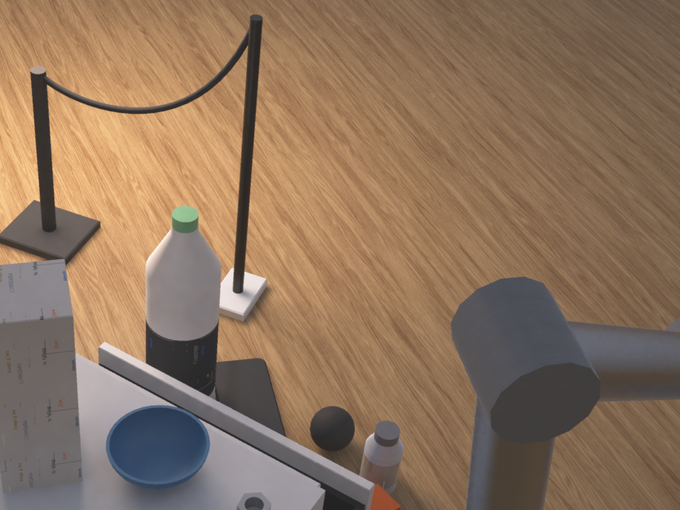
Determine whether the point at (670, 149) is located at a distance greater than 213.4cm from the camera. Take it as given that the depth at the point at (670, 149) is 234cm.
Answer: yes
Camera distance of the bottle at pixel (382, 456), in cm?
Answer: approximately 151.4cm
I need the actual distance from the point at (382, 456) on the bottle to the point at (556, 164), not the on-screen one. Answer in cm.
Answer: approximately 94.1cm
